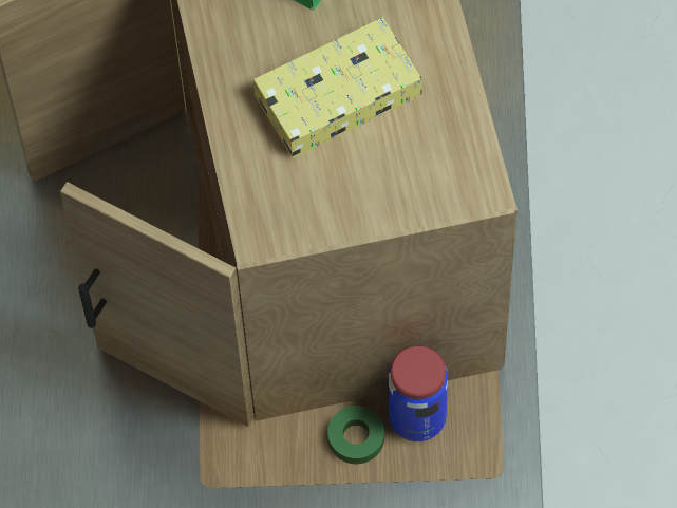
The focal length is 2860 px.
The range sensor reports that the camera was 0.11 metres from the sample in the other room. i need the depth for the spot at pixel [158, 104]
approximately 3.62 metres
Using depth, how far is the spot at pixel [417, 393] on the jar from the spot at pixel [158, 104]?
approximately 0.55 metres
